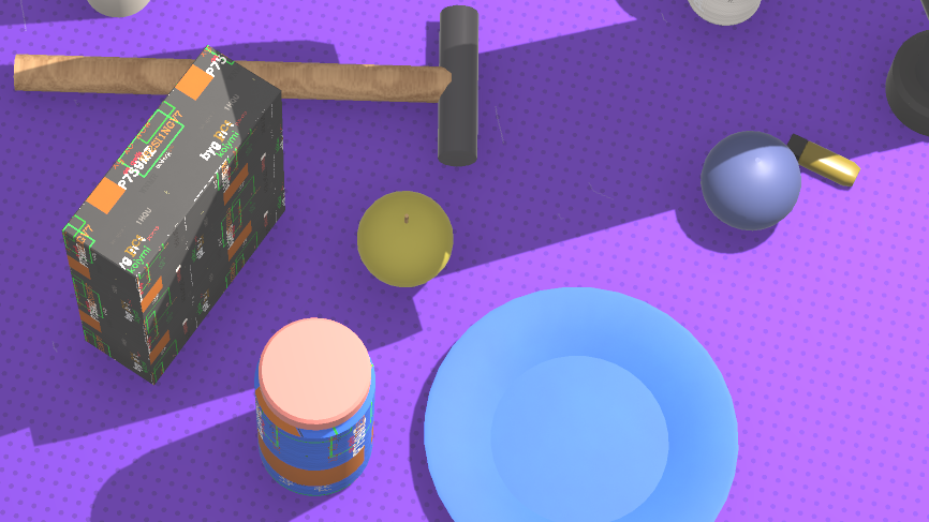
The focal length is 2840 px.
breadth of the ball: 7 cm
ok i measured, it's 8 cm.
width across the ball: 8 cm
